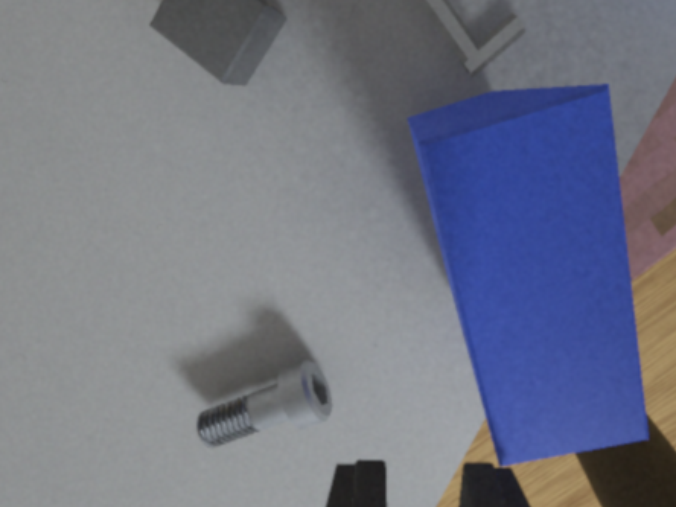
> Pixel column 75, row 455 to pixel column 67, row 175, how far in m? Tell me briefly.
Around 0.129 m.
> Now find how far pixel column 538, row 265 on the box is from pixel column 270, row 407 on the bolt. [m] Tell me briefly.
About 0.133 m apart.
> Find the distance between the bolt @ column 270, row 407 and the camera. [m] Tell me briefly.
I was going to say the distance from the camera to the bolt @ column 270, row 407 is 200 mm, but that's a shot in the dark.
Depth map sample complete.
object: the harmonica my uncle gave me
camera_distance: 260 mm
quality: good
About 0.185 m.
